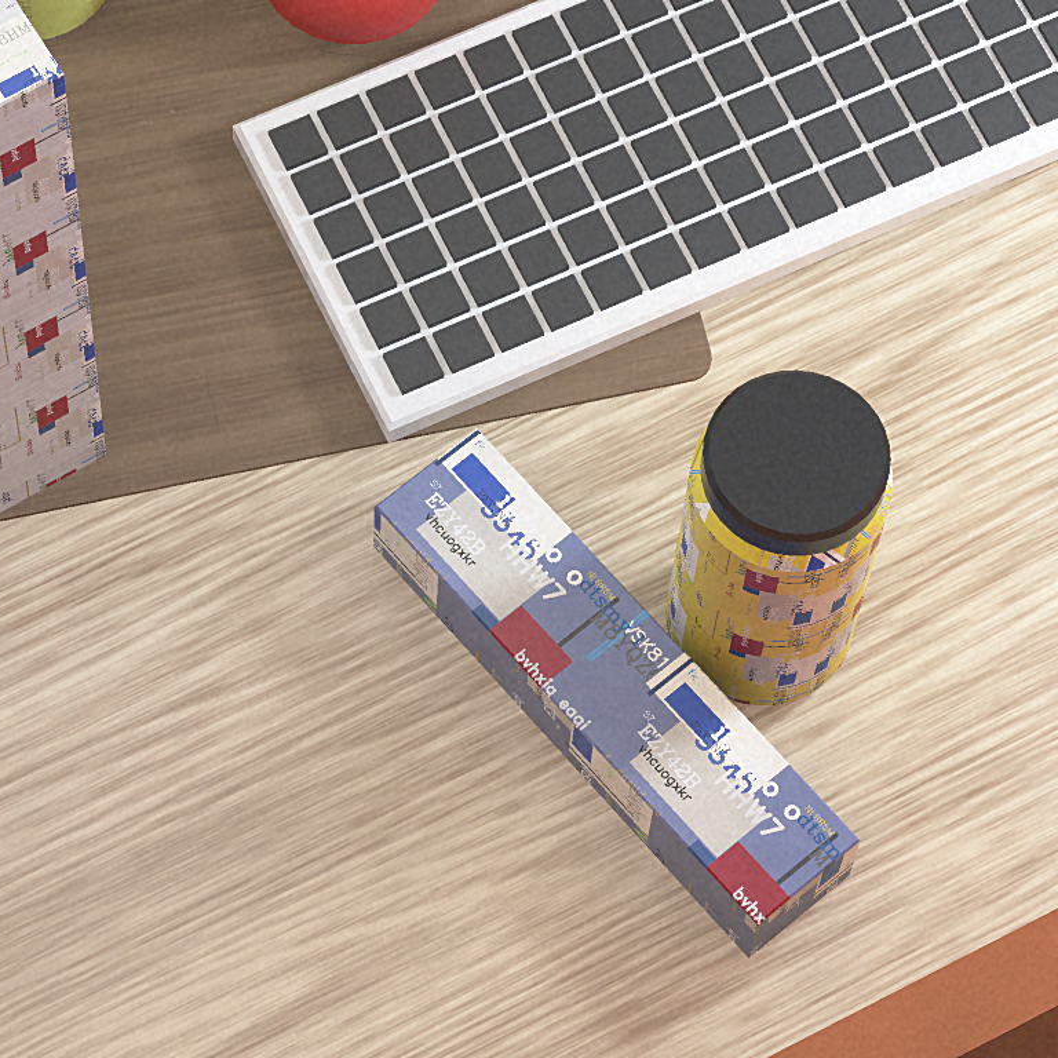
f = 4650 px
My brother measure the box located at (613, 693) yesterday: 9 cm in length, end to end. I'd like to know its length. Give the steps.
Actual size ≈ 9.0 cm (from the question)
No estimate is needed, so the answer is 9.0 cm.
